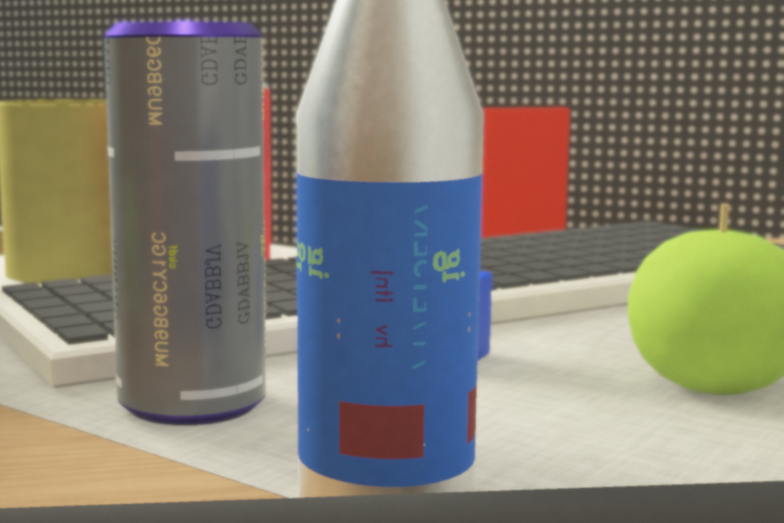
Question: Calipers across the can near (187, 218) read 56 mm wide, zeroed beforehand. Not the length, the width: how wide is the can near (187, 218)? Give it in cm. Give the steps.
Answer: Physical span = 5.6 cm (from the question)
So the width is 5.6 cm.
